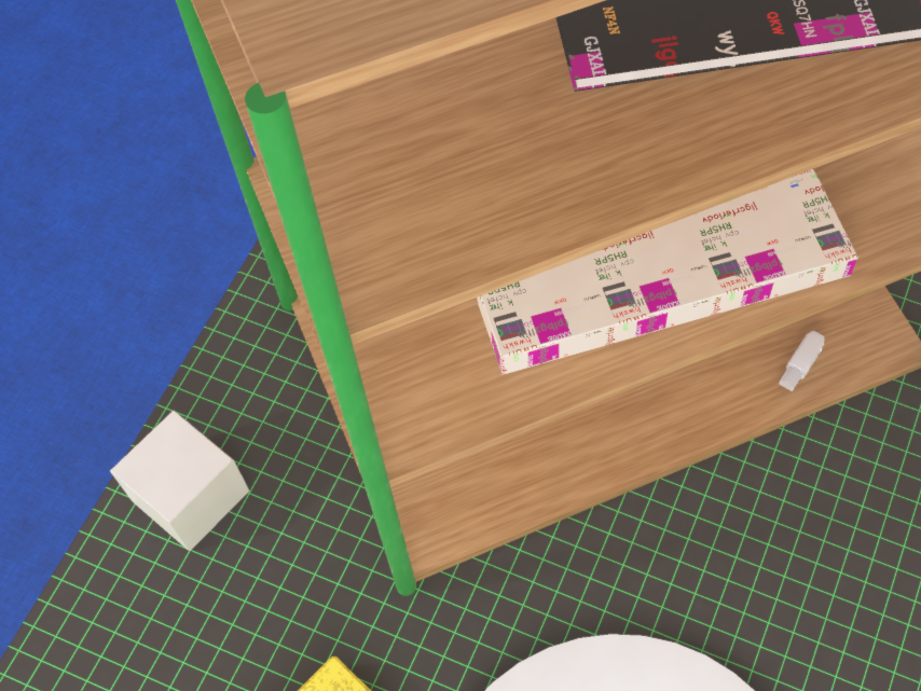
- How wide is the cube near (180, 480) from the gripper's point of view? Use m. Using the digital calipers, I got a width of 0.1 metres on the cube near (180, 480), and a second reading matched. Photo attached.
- 0.1 metres.
